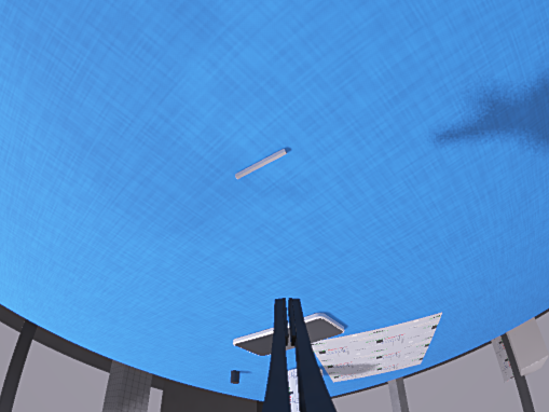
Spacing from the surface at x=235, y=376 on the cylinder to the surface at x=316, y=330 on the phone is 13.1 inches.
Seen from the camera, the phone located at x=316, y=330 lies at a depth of 19.5 inches.
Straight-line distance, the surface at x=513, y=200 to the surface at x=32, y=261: 28.2 inches.
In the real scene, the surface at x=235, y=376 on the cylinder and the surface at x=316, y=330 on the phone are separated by 13.1 inches, point to point.
